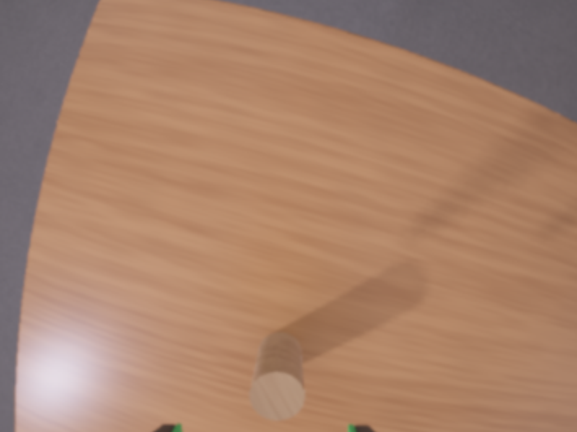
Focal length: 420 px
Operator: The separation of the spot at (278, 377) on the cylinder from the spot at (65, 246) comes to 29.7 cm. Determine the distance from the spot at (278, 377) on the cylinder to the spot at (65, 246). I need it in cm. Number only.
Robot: 29.7
